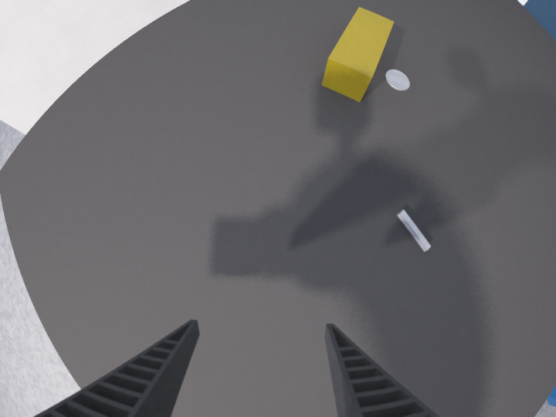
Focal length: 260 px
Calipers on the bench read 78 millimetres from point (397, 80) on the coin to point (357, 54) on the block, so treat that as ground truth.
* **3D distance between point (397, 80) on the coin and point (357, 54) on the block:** 78 millimetres.
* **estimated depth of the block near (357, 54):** 221 millimetres.
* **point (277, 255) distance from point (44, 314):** 311 millimetres.
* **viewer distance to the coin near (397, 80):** 264 millimetres.
